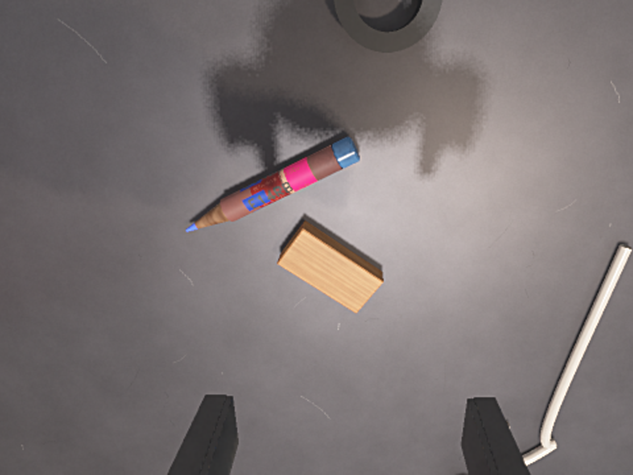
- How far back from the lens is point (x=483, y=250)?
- 276 millimeters
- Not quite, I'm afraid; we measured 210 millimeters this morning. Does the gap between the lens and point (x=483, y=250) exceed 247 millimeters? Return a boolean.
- False
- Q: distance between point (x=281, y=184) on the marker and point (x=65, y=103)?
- 95 millimeters
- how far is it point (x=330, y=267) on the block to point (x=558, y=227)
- 105 millimeters
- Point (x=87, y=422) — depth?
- 272 millimeters
